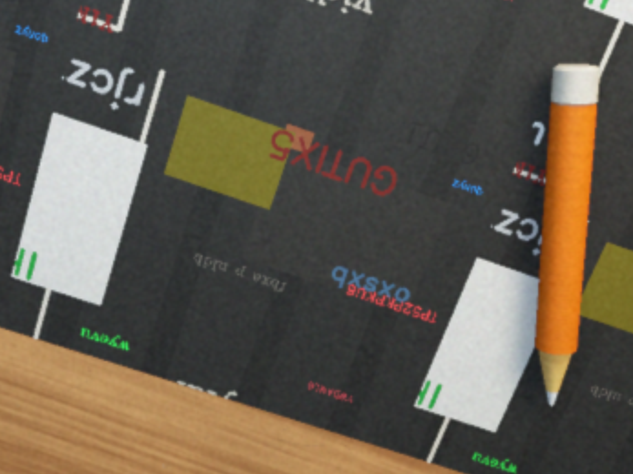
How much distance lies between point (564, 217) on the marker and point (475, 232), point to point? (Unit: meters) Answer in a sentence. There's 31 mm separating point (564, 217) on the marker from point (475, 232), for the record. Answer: No need to estimate: it's 0.031 m.
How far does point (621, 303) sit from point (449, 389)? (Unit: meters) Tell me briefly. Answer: 0.068 m
